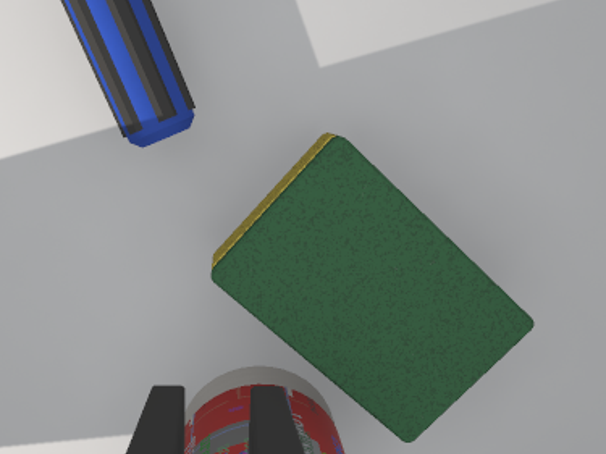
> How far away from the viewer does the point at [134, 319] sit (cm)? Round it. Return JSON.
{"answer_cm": 21}
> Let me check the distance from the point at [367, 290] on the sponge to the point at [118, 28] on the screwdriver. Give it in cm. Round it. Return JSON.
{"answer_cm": 11}
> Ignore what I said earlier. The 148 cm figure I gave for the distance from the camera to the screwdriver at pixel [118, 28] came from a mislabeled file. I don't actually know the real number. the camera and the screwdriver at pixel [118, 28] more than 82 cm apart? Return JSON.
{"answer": false}
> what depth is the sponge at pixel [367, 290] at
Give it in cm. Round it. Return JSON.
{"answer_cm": 19}
